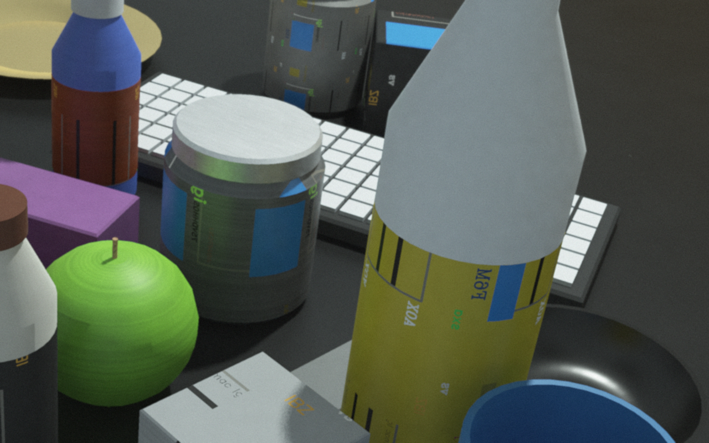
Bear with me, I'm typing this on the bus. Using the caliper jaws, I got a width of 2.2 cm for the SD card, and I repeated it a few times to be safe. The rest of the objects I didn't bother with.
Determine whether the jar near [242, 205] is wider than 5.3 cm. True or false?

true

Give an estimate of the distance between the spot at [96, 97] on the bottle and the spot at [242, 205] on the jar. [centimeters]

14.7

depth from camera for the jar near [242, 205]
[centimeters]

56.8

